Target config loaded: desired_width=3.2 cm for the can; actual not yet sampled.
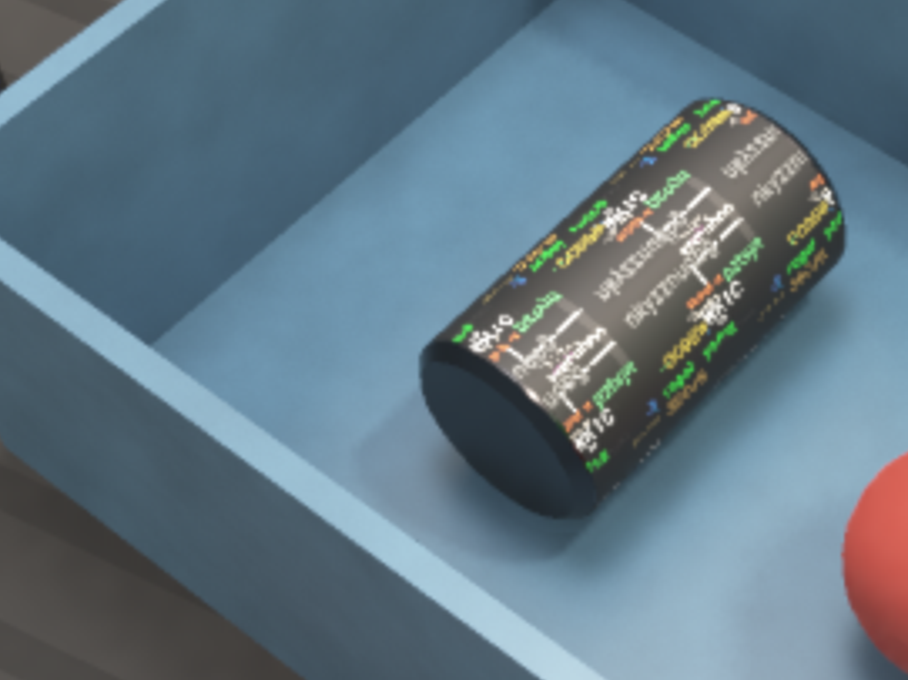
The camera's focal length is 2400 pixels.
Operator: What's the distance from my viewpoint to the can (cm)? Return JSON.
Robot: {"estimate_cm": 66.4}
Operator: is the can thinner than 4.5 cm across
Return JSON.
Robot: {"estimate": false}
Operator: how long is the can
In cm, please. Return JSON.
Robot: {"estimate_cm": 13.2}
